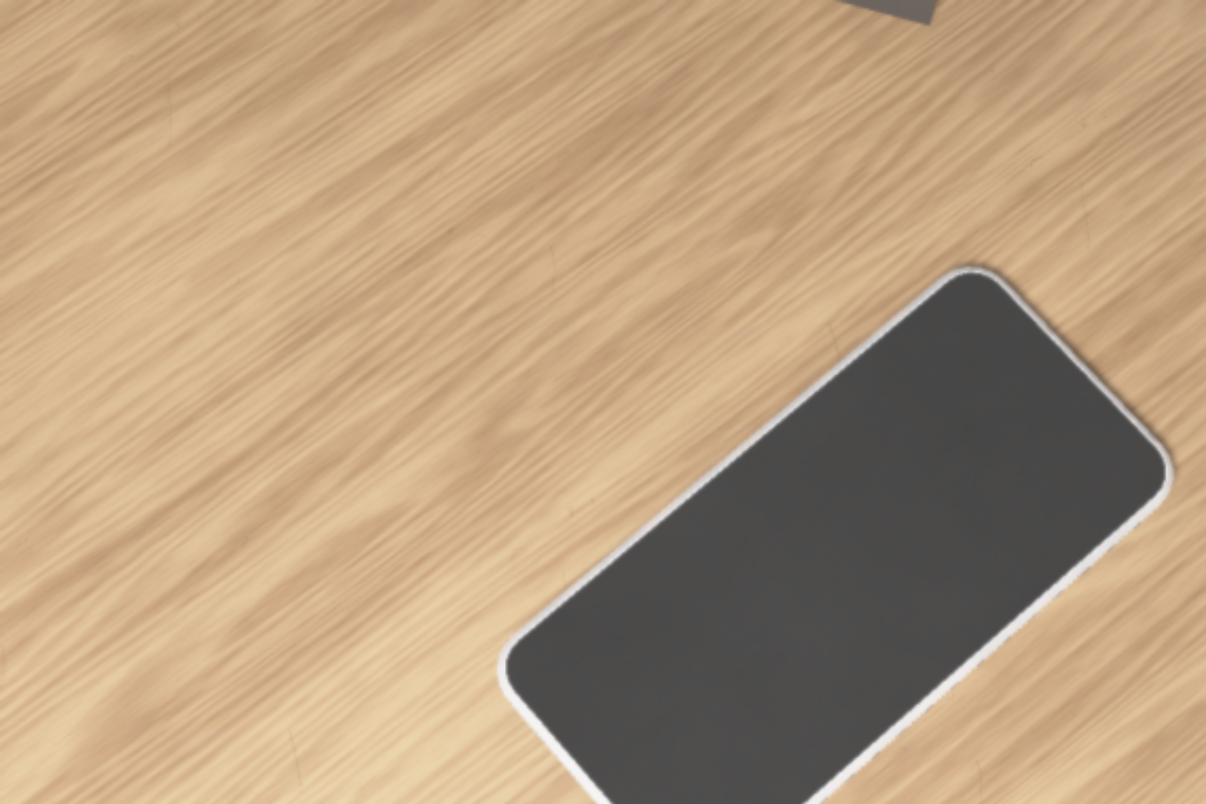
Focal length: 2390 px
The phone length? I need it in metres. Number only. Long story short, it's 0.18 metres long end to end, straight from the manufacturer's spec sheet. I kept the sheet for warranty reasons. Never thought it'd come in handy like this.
0.18

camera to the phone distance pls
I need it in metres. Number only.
0.644

